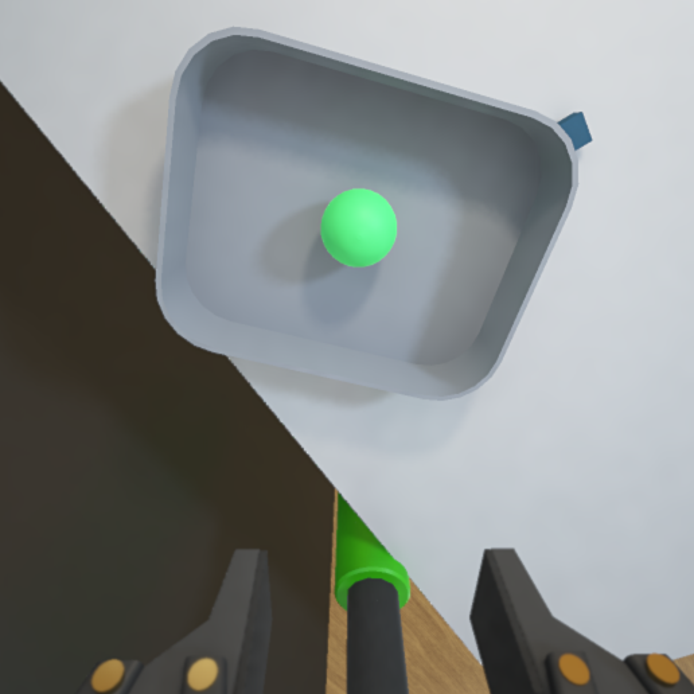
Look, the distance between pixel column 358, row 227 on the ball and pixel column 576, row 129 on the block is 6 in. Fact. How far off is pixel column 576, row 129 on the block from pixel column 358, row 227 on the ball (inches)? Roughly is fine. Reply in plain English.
6 in, going by the figure you gave.
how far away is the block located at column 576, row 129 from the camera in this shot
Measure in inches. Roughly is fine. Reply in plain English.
The camera is 11 in from the block located at column 576, row 129.
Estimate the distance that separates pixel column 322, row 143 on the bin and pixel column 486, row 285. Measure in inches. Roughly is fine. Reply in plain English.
It comes to 6 in.
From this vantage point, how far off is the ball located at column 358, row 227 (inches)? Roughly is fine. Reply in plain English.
The depth is 10 in.
